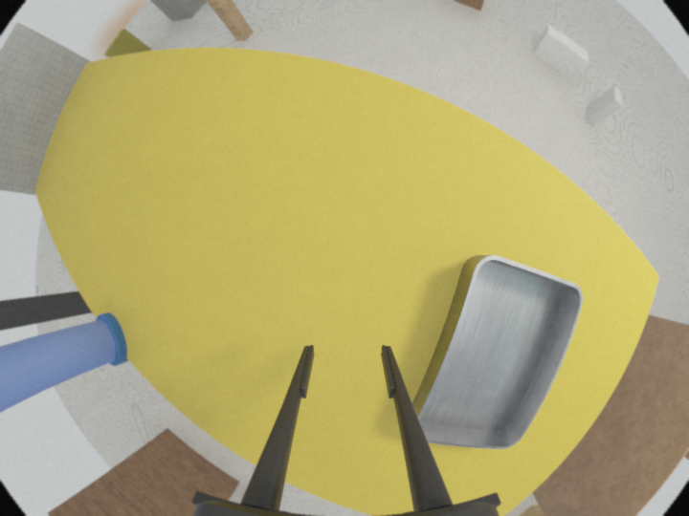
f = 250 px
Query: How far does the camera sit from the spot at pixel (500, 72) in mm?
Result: 923 millimeters
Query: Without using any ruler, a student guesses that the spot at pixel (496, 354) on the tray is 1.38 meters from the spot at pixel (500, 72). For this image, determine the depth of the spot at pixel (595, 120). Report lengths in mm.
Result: 771 millimeters
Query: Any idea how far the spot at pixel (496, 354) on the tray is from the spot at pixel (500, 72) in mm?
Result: 1471 millimeters
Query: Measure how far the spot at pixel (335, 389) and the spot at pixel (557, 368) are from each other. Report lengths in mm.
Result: 224 millimeters
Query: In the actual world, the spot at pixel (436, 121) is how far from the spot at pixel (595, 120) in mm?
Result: 1569 millimeters
